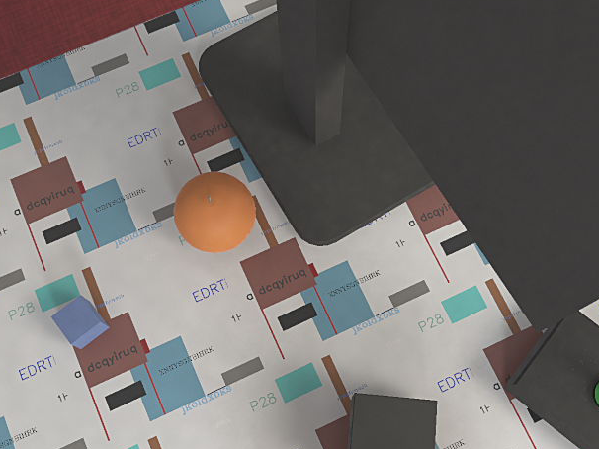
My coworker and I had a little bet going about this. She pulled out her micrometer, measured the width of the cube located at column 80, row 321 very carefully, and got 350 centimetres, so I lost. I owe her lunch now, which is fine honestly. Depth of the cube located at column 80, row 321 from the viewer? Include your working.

350 centimetres can't be right, so I'll go by the picture.
Actual span ≈ 3.1 cm
Opposite edges: (64, 334), (96, 310)
Apparent span = √((96 − 64)² + (334 − 310)²) = 40 px
Focal length ≈ 790 px
Distance = focal length × actual span / apparent span = 790 × 3.1 / 40 = 61.2 cm
